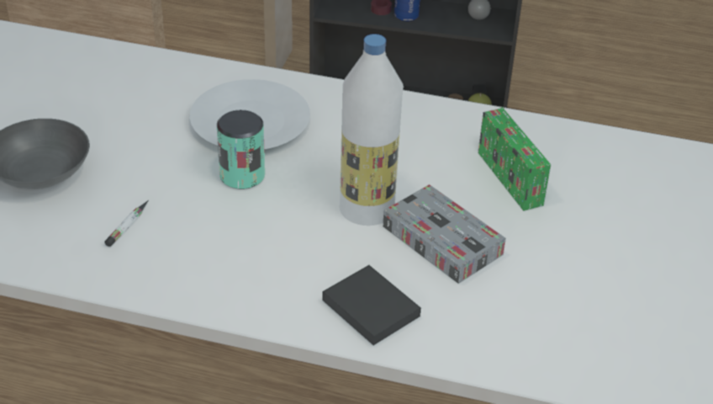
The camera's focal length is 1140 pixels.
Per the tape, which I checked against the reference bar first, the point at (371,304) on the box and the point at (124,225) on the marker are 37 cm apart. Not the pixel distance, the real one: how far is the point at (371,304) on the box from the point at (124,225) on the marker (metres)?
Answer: 0.37
